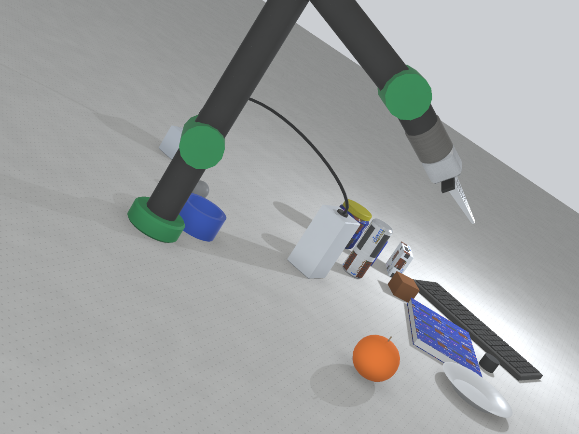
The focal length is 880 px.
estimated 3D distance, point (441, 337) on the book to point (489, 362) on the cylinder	0.13 m.
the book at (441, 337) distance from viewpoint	1.88 m.
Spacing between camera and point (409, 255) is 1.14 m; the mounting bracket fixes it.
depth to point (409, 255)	1.14 m.
